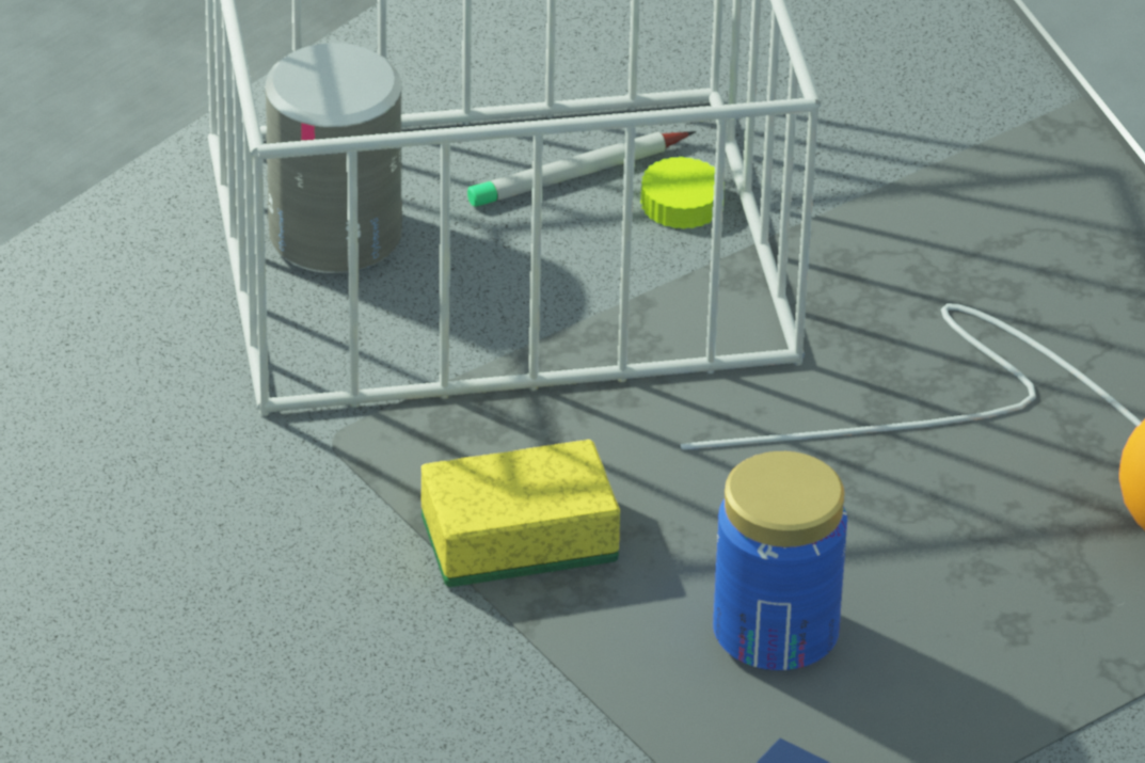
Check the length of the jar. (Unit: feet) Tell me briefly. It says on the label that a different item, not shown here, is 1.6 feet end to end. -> 0.4 feet or so.
